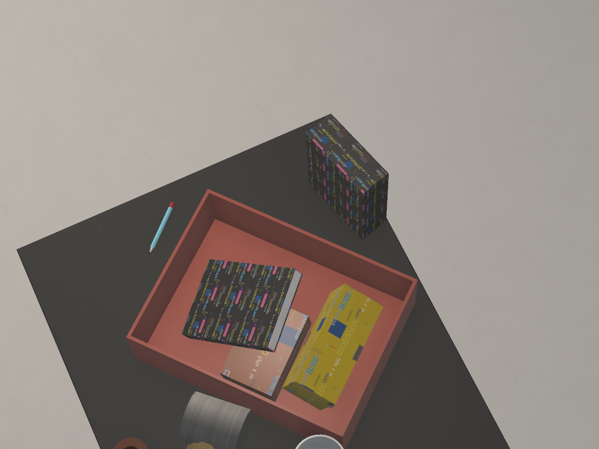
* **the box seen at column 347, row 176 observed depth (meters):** 2.4
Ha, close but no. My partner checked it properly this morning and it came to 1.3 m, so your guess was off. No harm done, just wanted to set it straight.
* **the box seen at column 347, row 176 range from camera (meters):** 1.3
